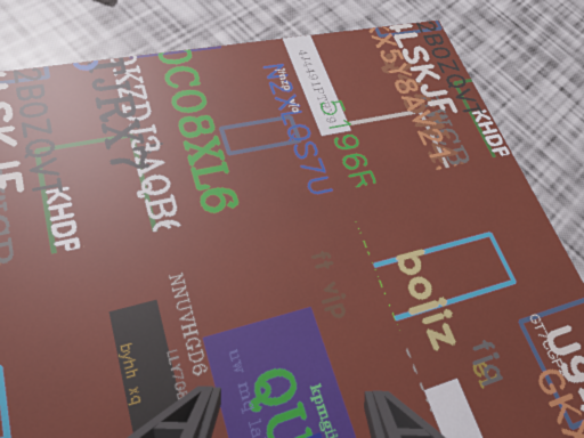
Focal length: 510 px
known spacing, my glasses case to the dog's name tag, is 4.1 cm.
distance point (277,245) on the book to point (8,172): 7.7 cm
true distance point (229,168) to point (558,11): 20.4 cm
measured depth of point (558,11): 25.8 cm
